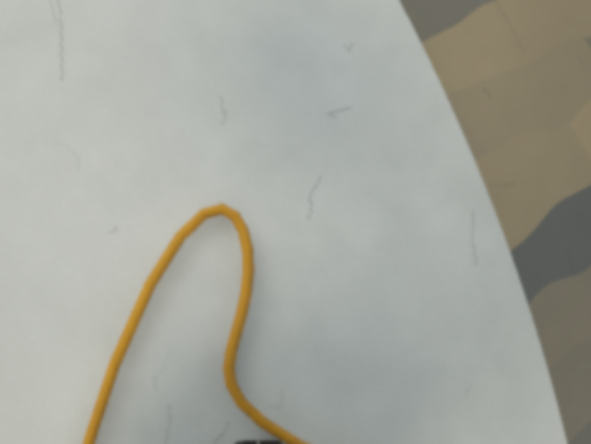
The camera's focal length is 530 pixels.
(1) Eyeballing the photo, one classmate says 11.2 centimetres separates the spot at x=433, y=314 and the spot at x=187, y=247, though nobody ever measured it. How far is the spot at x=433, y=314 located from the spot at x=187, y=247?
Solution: 7.3 centimetres
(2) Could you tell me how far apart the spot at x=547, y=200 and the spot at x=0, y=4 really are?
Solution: 19.1 centimetres
